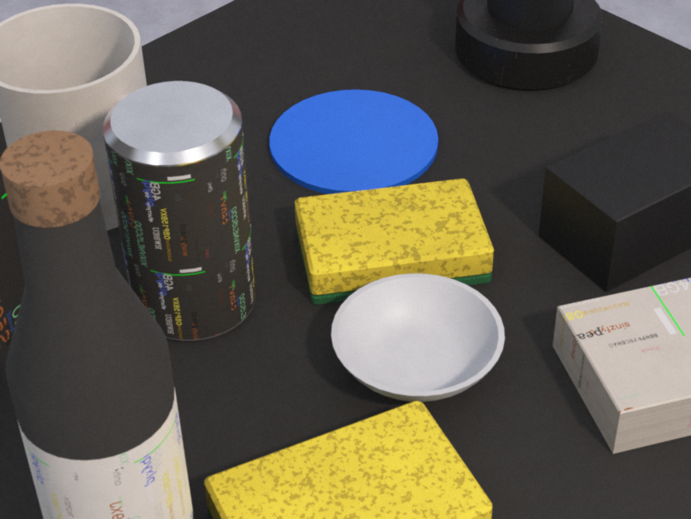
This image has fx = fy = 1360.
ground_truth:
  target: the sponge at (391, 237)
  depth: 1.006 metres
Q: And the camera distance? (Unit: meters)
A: 1.006 metres
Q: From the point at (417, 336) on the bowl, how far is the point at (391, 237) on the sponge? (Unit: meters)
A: approximately 0.083 metres
